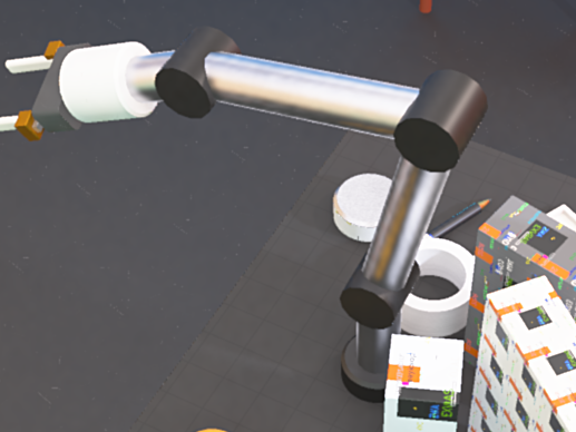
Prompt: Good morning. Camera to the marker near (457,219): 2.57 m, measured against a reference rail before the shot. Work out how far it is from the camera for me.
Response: The marker near (457,219) has a depth from the camera of 2.57 m.

